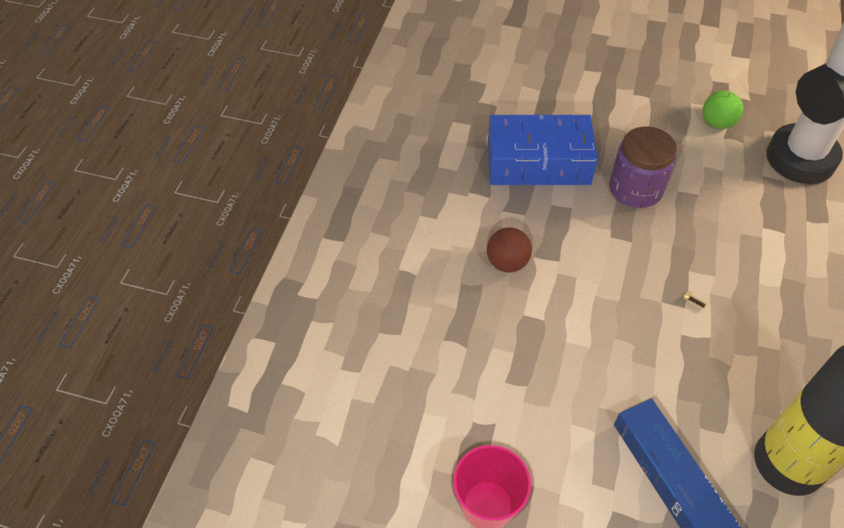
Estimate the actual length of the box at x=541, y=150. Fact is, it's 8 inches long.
8 inches
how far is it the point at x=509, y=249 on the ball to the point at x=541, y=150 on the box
approx. 9 inches
